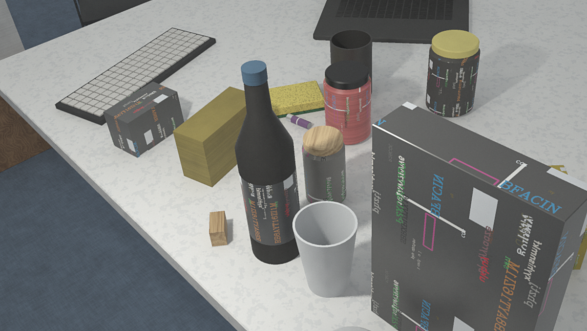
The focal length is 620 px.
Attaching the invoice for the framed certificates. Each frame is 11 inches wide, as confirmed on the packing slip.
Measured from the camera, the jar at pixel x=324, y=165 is 36 inches away.
